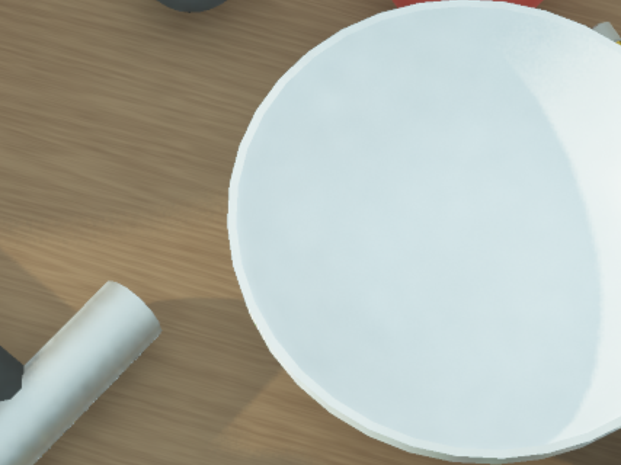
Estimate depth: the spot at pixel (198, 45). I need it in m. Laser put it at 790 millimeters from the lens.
0.79m
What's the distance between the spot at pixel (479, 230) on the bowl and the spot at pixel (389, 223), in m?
0.028m
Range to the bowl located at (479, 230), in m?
0.764m
